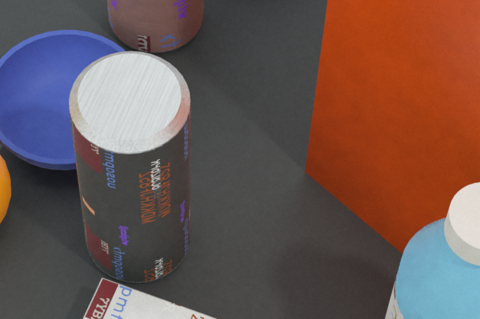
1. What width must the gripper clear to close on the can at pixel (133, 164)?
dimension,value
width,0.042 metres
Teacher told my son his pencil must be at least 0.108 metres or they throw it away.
0.042 metres.
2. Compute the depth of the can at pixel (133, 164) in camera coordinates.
0.516 metres.
